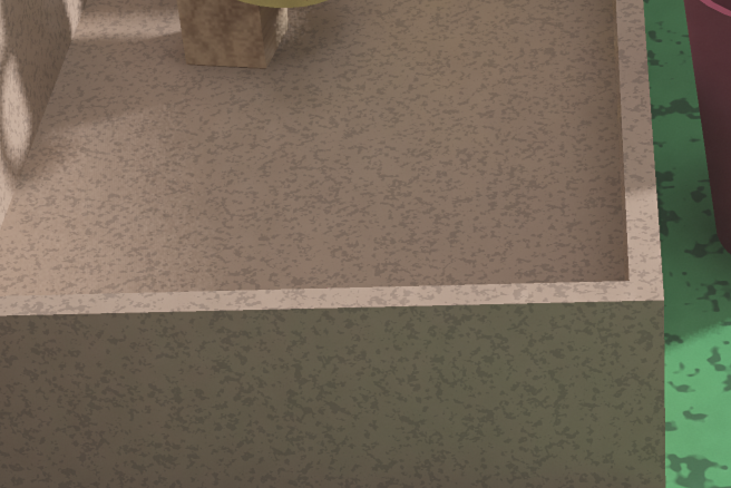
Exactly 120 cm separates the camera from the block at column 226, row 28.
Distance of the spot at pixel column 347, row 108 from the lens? 116.9 cm
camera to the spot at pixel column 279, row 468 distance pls 91.3 cm
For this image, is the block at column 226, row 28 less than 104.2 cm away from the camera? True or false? false
